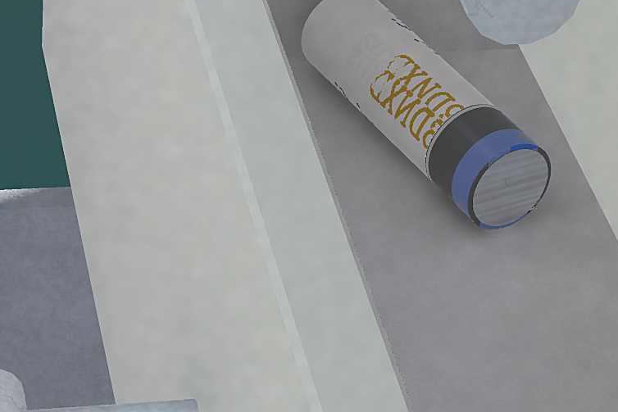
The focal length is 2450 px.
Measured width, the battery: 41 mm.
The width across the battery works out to 41 mm.
